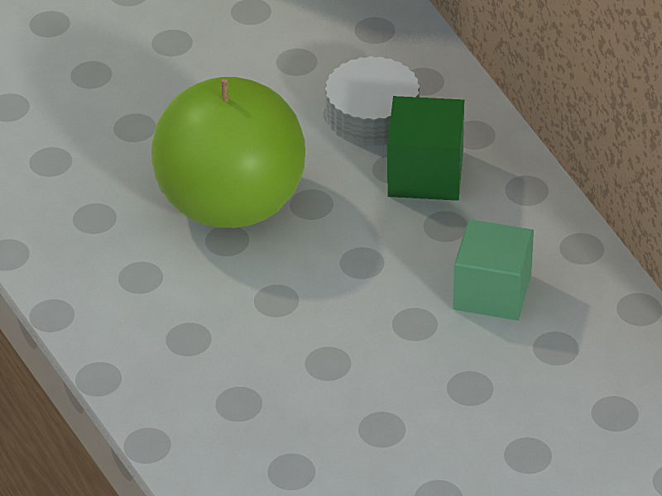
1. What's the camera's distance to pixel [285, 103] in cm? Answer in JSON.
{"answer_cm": 109}
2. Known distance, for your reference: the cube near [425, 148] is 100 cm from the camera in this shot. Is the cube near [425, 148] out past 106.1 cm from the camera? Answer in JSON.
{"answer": false}
